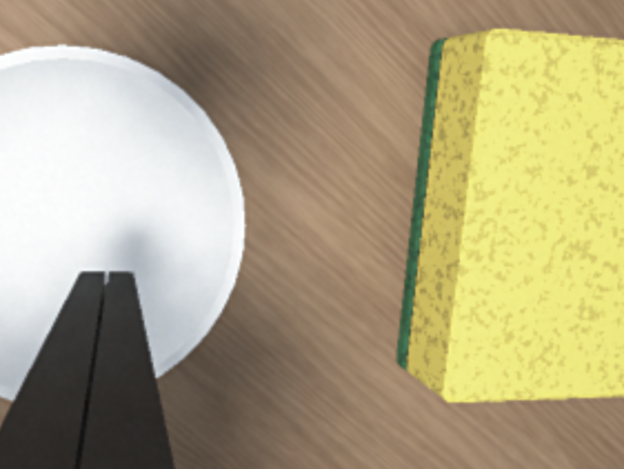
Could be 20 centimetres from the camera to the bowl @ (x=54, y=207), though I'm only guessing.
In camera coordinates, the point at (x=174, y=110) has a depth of 16.4 centimetres.
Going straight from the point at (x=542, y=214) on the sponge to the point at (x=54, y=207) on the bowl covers 14.9 centimetres.
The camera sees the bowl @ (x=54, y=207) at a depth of 17.5 centimetres.
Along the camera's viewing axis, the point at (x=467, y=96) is 20.1 centimetres out.
